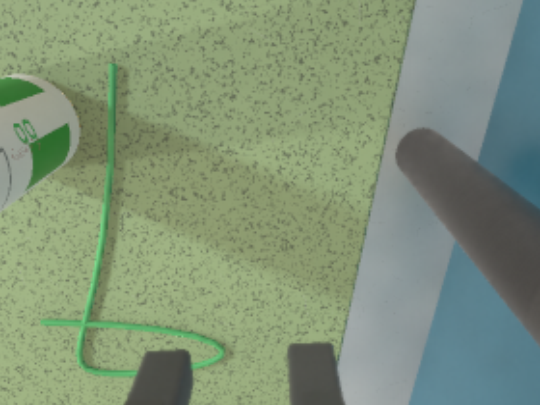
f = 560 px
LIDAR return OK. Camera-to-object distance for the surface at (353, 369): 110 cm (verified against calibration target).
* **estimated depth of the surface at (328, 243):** 34 cm.
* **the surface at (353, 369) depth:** 110 cm.
